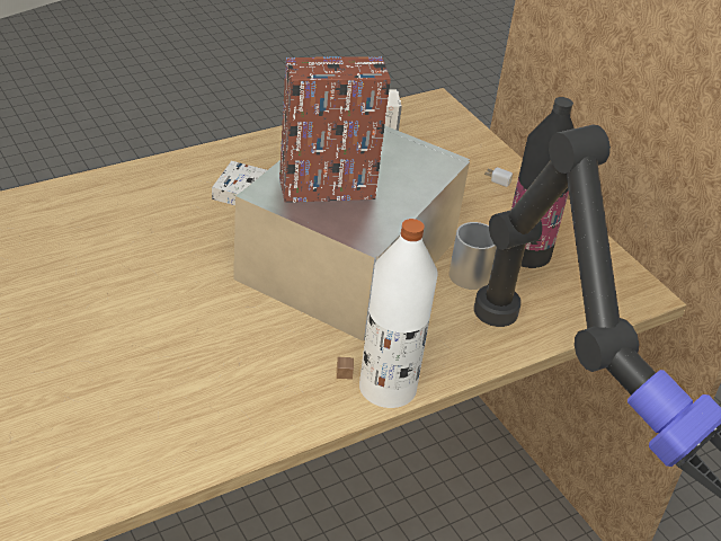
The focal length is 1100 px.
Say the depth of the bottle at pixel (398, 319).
1.52 m

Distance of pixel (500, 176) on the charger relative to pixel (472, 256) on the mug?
0.32 m

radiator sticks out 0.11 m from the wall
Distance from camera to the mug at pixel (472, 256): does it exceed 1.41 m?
yes

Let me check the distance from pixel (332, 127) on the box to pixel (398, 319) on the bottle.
0.32 m

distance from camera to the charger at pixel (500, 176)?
2.09 m

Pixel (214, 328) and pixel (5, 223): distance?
0.44 m

